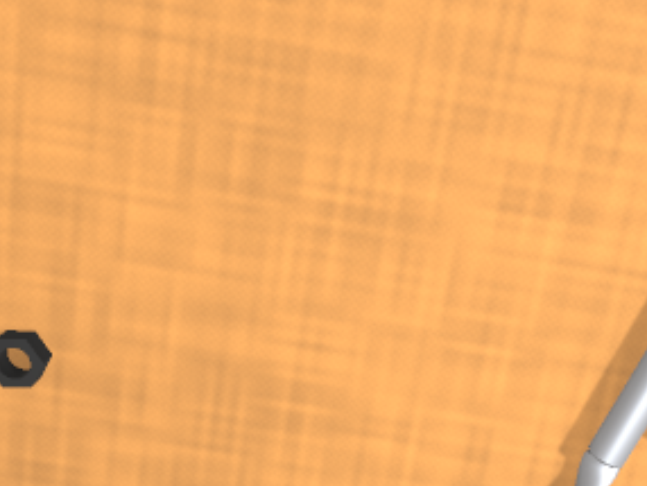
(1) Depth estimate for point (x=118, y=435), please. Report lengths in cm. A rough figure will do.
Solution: 26
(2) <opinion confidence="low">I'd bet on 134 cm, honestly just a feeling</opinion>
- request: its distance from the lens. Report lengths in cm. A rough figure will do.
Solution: 26
